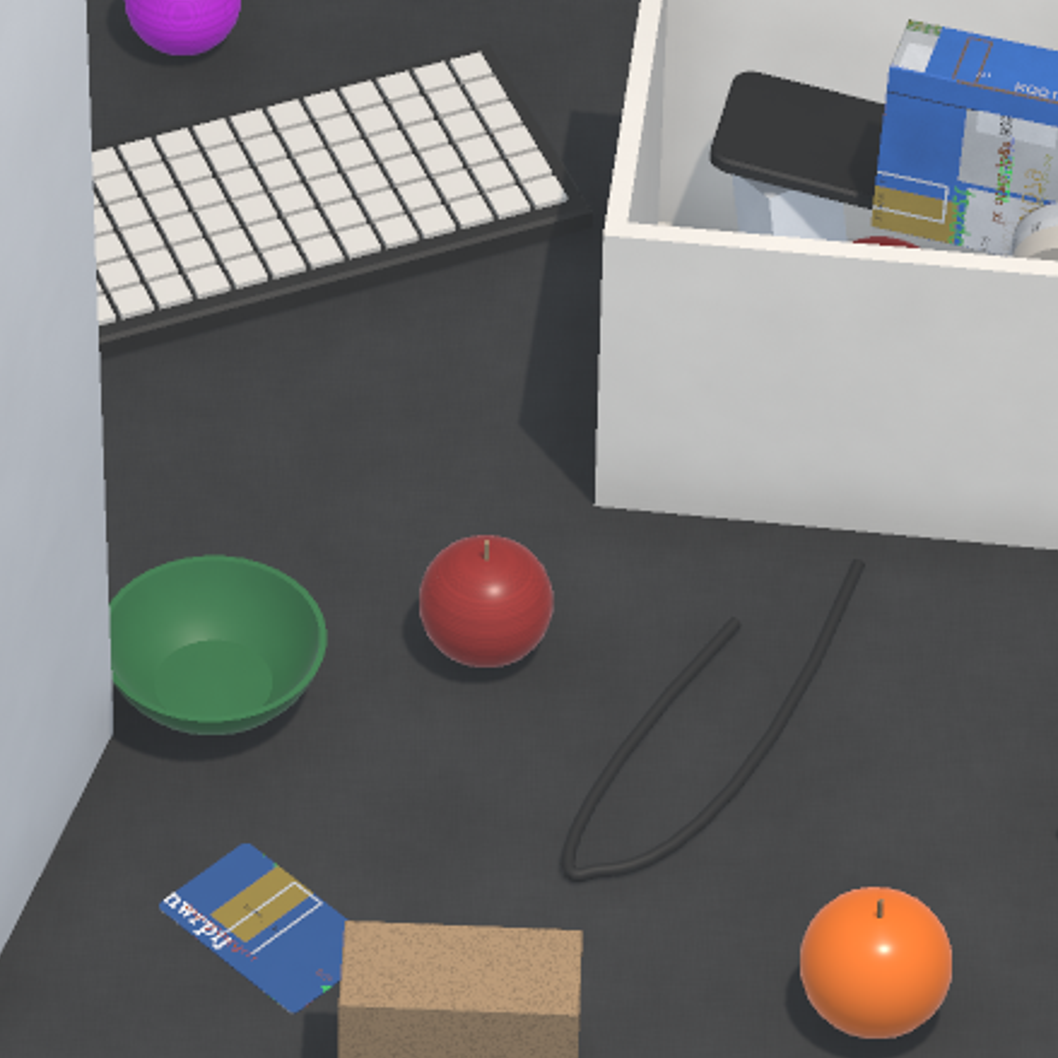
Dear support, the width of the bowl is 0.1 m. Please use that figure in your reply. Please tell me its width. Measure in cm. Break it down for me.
Actual size ≈ 10.0 cm (as stated)
No estimate is needed, so the answer is 10.0 cm.
